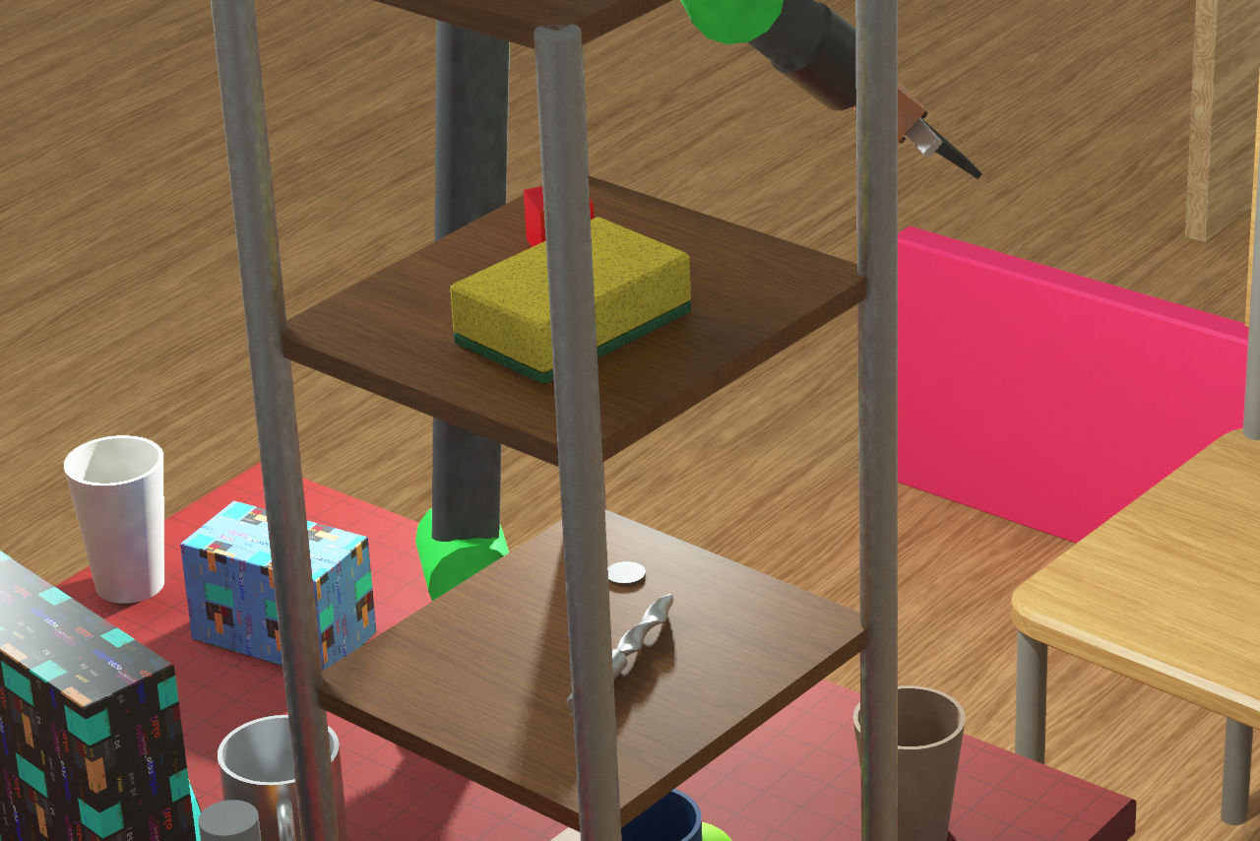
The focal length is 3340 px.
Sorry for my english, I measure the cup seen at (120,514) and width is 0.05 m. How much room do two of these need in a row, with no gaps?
That would be 0.1 m.
